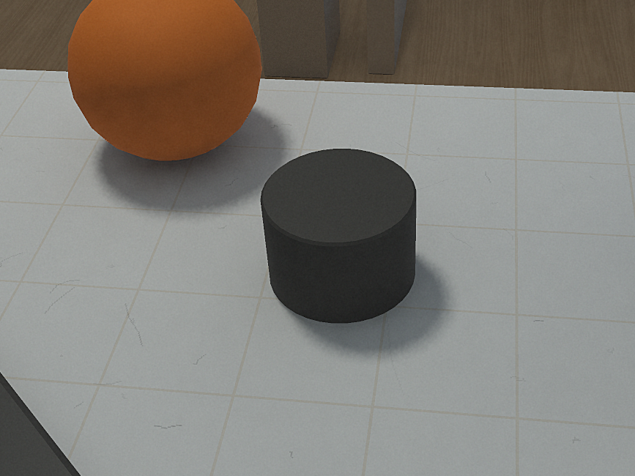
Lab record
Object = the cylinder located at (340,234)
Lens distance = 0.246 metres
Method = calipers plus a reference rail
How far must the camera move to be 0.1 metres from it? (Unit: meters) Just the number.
0.146

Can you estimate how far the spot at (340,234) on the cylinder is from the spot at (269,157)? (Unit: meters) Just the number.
0.084

